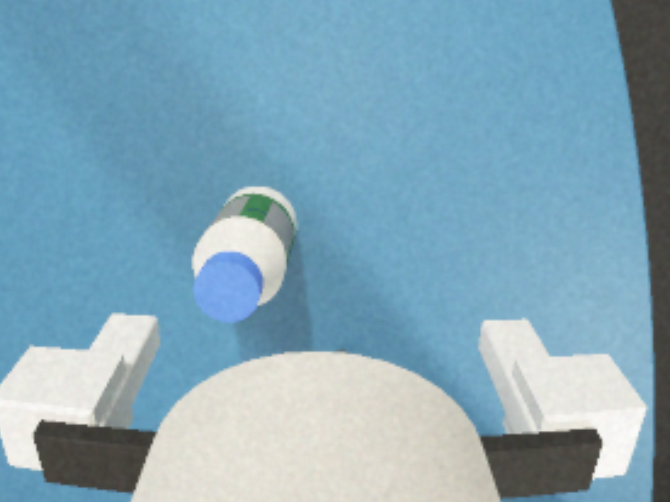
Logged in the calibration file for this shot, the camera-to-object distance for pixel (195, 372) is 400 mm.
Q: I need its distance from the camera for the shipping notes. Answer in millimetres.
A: It's 400 mm.
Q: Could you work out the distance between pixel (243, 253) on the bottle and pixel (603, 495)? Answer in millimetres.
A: It comes to 340 mm.
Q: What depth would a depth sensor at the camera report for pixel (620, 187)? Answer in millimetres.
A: 346 mm from the camera.
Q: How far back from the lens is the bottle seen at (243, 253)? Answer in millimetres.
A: The depth is 282 mm.
